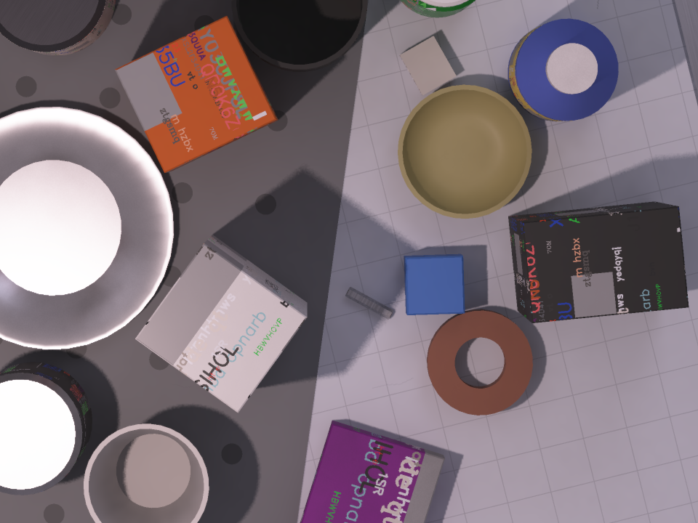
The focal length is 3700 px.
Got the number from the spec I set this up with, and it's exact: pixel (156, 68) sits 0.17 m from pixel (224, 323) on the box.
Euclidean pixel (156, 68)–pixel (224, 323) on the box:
0.17 m
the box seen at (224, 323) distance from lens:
2.19 m
